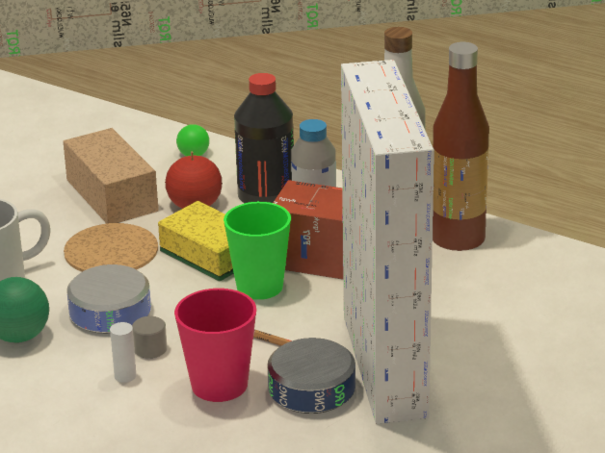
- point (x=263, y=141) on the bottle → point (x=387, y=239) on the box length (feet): 1.4
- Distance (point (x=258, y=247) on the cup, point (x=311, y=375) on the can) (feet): 0.6
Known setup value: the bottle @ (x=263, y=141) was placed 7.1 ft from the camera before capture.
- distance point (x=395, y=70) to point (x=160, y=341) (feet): 1.3
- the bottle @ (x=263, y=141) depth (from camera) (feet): 7.1
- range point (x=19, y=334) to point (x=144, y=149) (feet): 1.5
